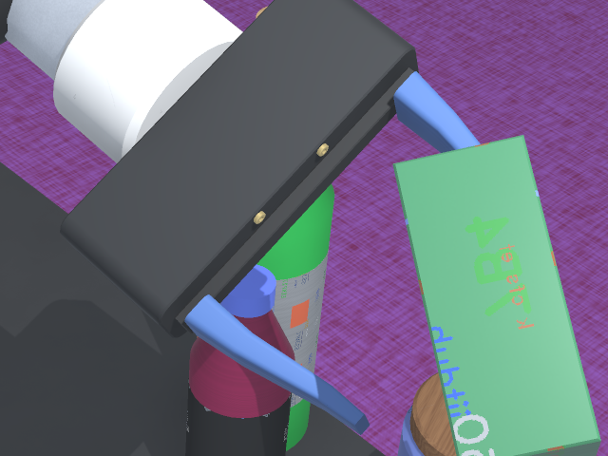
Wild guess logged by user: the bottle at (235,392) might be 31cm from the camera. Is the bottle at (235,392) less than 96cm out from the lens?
yes
